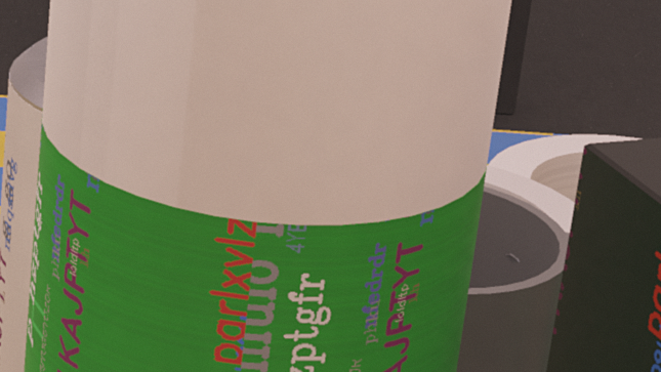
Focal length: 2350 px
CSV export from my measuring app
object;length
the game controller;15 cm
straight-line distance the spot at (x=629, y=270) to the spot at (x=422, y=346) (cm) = 4.6
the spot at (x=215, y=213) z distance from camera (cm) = 42.2
